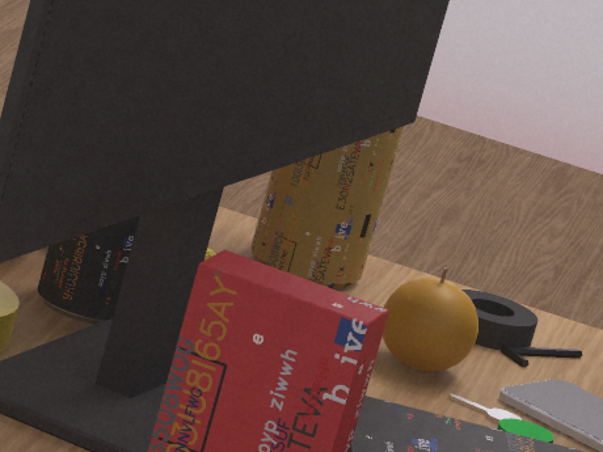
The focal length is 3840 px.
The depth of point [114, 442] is 2.23 m.
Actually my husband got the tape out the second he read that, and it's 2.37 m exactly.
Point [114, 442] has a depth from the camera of 2.37 m.
